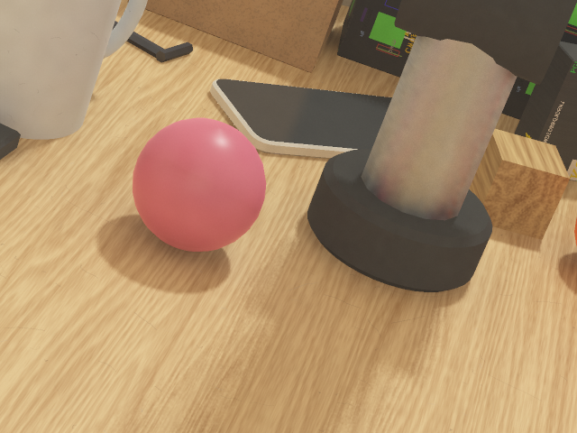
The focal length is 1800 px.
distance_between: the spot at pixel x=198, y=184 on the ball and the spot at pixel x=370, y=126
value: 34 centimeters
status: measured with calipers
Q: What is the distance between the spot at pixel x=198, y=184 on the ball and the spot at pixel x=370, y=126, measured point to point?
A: 34 centimeters
